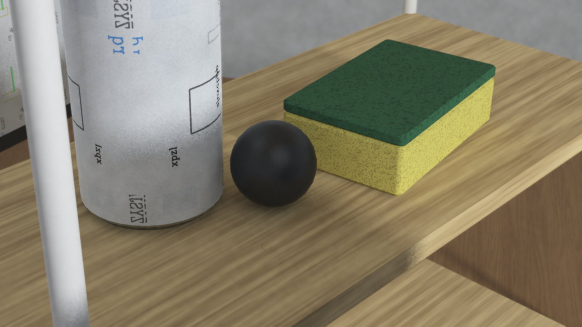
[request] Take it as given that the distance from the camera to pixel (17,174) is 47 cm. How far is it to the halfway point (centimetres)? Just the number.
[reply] 23.5
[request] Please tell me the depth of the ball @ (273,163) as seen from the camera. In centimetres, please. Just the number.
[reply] 42
